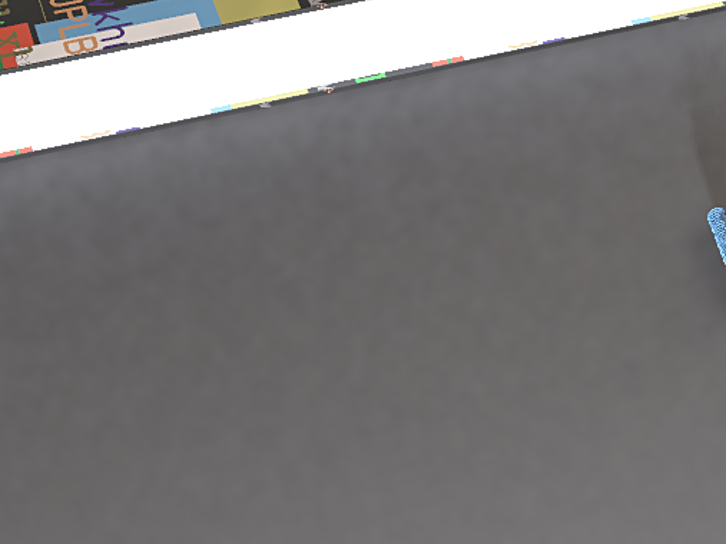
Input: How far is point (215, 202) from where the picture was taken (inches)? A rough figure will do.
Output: 18 inches
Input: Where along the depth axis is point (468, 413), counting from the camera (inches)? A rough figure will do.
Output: 17 inches
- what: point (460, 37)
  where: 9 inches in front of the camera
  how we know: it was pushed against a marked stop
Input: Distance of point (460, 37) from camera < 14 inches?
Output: yes
